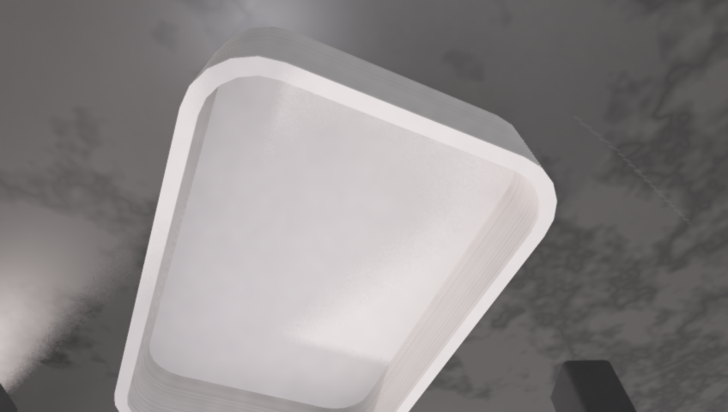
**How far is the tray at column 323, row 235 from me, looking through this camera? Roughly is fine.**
Approx. 14 cm

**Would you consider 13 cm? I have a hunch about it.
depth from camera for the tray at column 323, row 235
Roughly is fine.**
Approx. 14 cm

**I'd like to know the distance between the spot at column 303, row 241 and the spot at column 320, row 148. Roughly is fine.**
Approx. 3 cm

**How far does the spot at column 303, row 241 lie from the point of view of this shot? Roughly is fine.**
Approx. 15 cm

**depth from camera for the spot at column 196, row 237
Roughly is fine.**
Approx. 14 cm

